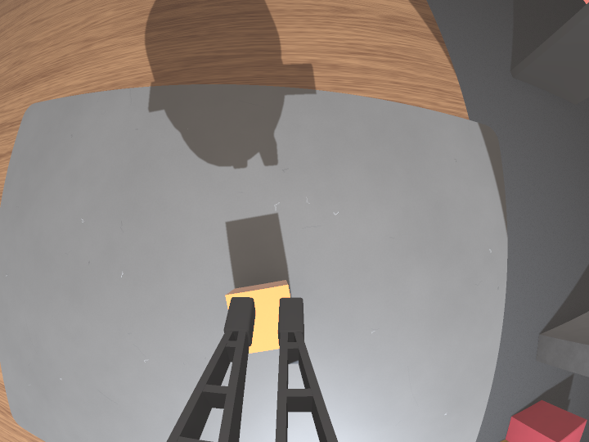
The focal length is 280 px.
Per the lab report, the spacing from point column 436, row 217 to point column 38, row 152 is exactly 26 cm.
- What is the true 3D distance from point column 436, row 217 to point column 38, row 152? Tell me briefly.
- 26 cm
